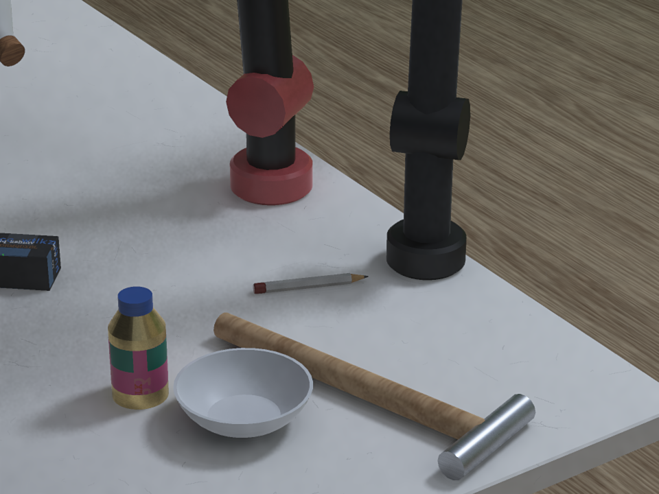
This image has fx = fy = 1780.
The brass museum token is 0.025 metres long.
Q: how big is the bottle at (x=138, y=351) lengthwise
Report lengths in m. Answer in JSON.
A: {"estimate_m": 0.11}
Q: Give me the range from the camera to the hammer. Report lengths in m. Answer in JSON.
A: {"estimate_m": 1.54}
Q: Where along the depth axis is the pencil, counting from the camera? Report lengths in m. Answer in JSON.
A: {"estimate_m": 1.75}
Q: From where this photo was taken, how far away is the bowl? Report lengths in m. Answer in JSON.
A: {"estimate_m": 1.58}
